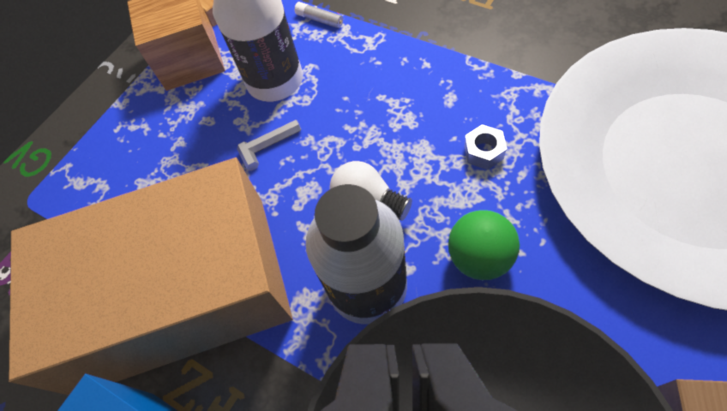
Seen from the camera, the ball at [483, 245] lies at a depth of 29.3 cm.
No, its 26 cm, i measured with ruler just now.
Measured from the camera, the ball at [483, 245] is 26 cm away.
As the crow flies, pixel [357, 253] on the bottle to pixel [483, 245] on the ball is 7.6 cm.
